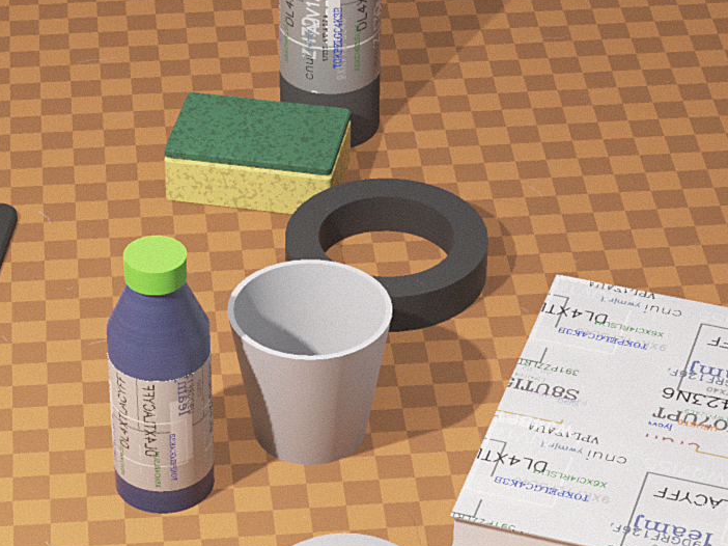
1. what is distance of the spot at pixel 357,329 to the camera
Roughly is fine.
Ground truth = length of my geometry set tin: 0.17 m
1.4 m
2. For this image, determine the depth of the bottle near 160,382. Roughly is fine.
1.3 m
